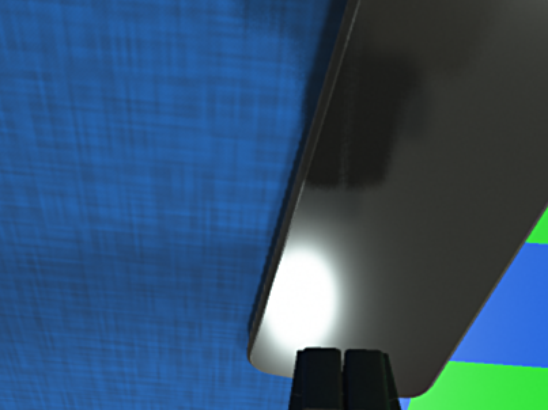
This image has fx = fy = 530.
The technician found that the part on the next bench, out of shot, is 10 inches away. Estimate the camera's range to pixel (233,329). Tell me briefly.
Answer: Along the camera's viewing axis, pixel (233,329) is 7.4 inches out.
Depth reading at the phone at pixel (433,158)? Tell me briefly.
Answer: Relative to the camera, the phone at pixel (433,158) sits at a depth of 5.3 inches.
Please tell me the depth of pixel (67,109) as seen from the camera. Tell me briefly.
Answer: The camera is separated from pixel (67,109) by 5.7 inches.
